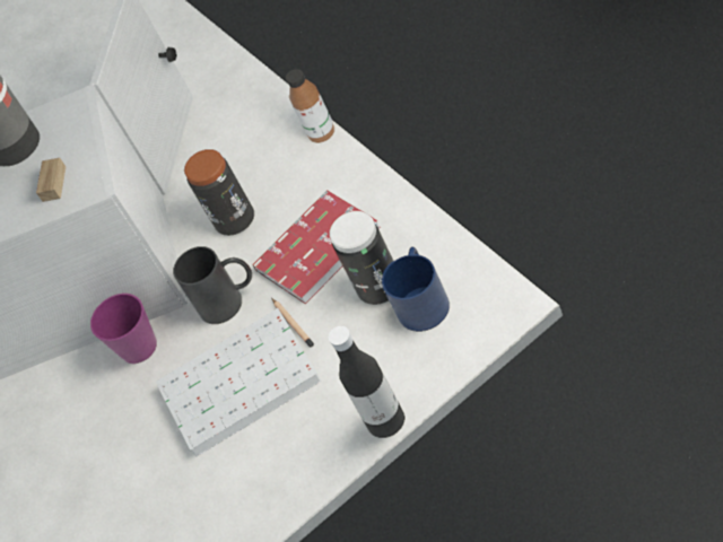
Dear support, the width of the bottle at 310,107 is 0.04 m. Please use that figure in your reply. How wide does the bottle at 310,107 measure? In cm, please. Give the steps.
Physical span = 4.0 cm (from the question)
Answer: 4.0 cm
